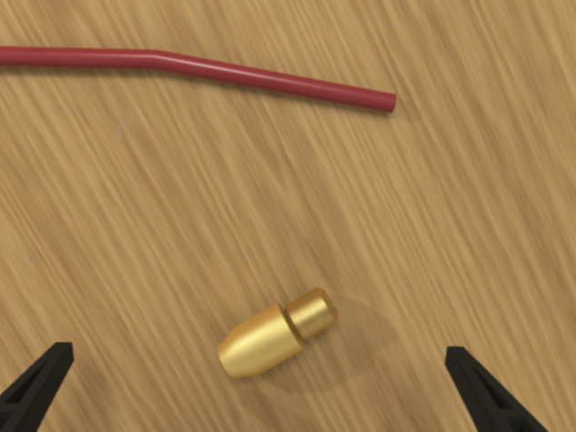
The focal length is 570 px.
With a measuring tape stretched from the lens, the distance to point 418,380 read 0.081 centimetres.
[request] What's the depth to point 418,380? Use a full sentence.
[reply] About 18 centimetres, going by the photo. Is 0.081 centimetres a typo?
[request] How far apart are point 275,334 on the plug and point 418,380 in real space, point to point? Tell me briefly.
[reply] Just about 5 centimetres.
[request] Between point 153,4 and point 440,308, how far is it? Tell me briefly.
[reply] roughly 12 centimetres
